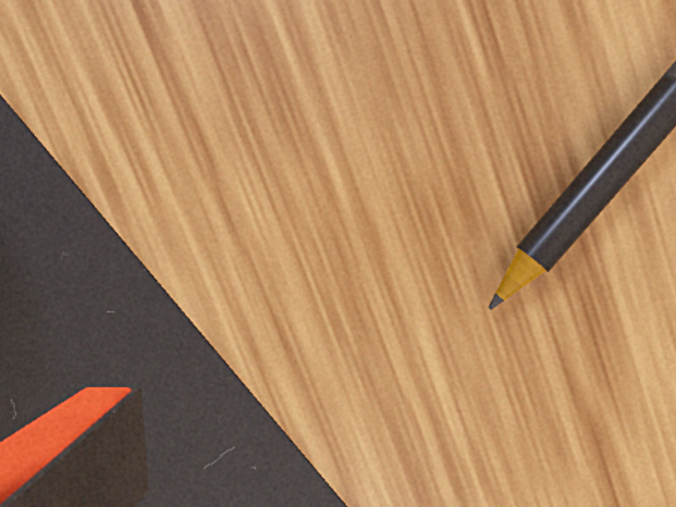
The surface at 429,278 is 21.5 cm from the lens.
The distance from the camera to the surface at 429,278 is 21.5 cm.
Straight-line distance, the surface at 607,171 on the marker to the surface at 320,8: 12.4 cm.
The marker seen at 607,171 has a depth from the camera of 18.7 cm.
